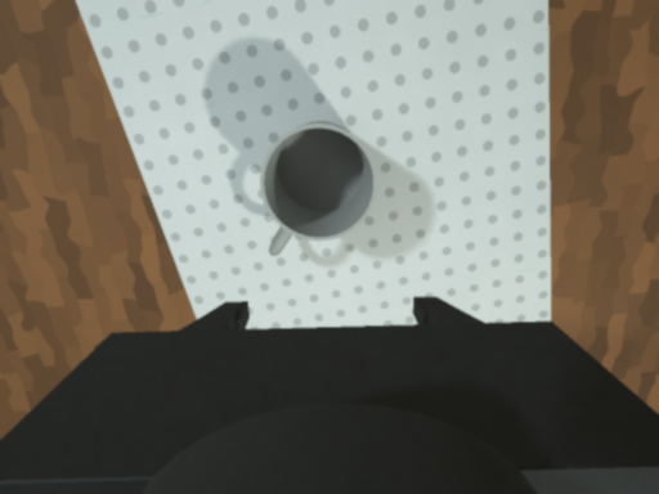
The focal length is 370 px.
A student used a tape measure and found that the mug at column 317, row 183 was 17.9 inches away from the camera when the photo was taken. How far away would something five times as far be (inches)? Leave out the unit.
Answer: 89.5
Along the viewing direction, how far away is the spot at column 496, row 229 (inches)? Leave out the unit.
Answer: 19
